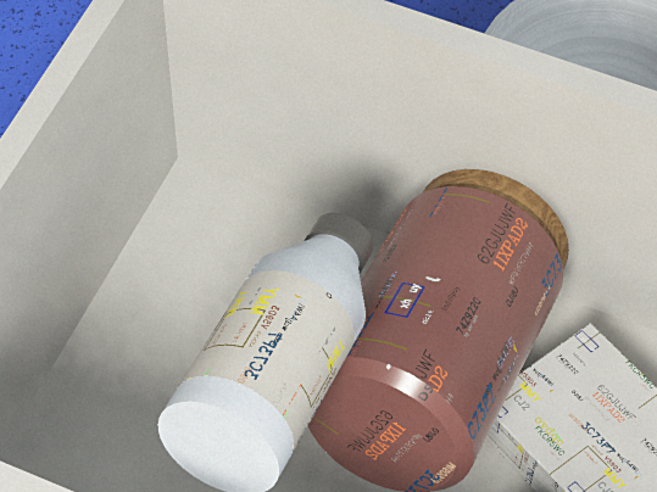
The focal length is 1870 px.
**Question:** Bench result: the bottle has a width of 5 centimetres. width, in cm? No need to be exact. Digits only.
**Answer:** 5

